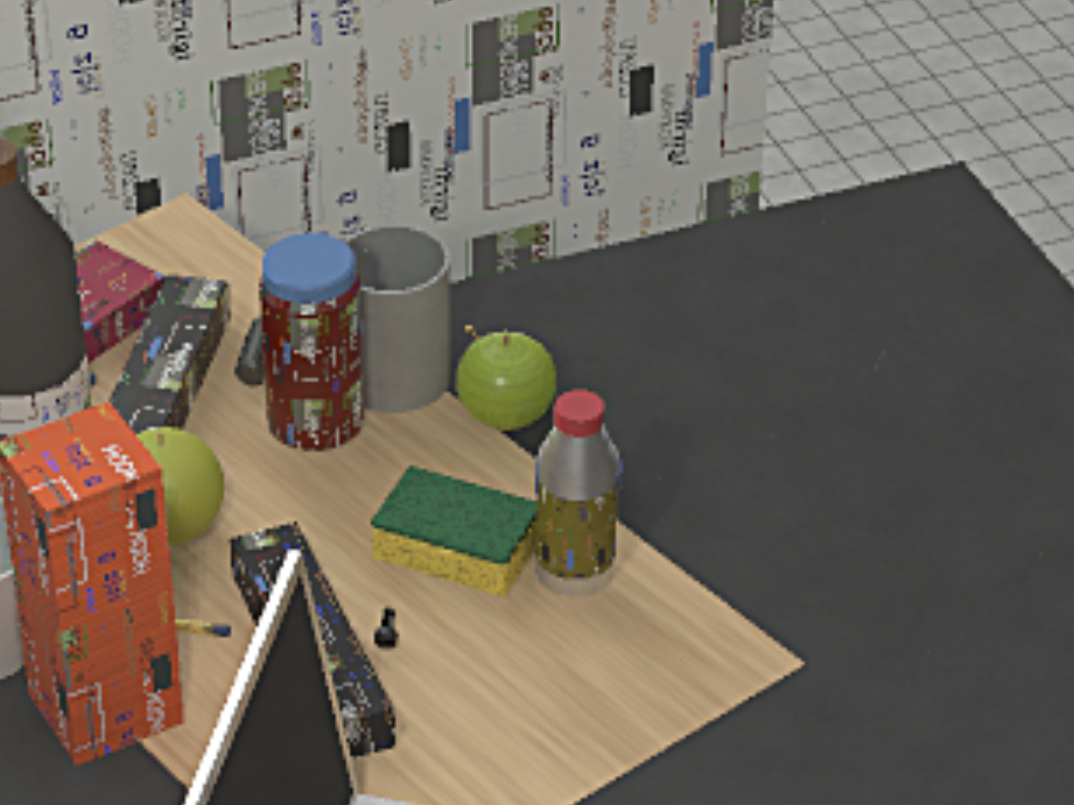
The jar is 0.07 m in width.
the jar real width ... 0.07 m
